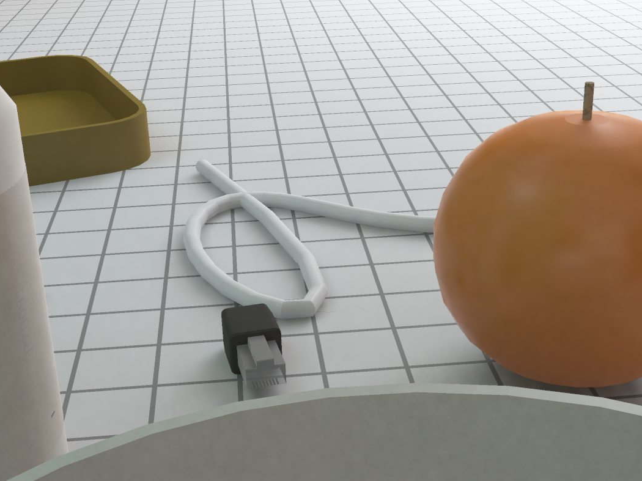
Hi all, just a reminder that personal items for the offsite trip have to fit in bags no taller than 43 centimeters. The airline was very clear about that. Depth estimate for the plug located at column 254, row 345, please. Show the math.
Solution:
Physical size: about 1.7 cm
Endpoints: (225, 350), (281, 342)
Apparent size = sqrt((281 - 225)^2 + (350 - 342)^2) = 57 px
Focal length: about 1020 px
Distance from the camera = focal length * physical size / apparent size = 1020 * 1.7 / 57 = 30.4 cm
